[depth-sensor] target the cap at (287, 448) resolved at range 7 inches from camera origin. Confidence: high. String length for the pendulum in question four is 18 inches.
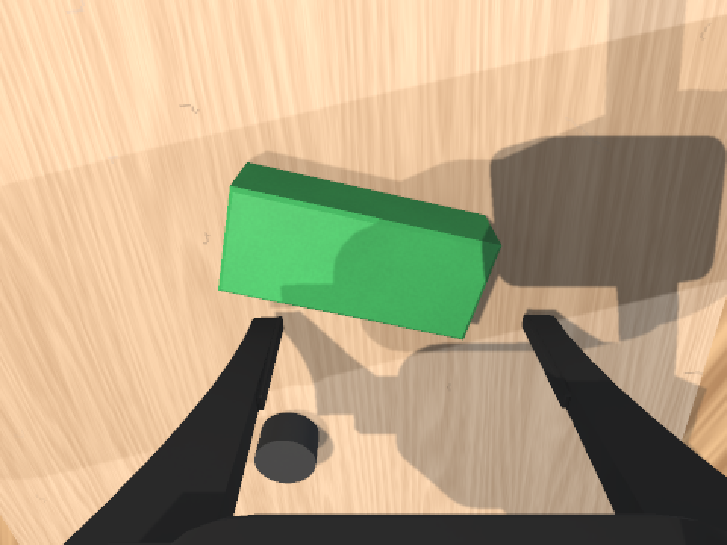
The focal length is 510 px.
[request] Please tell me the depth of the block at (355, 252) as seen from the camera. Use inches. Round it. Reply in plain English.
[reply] 5 inches.
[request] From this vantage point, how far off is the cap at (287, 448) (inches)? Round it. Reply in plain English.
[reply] Depth: 7 inches.
